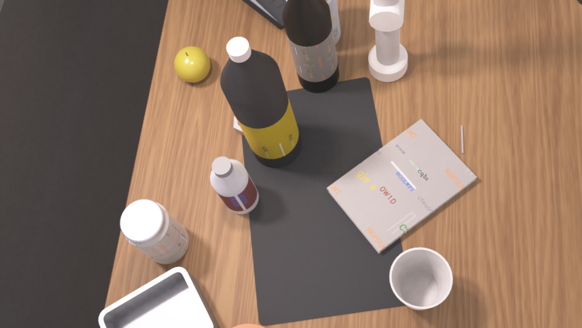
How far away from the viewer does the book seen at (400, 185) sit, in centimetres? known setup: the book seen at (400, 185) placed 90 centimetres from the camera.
90
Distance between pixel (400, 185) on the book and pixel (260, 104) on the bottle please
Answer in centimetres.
25.4
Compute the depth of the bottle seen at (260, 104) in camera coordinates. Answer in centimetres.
77.4
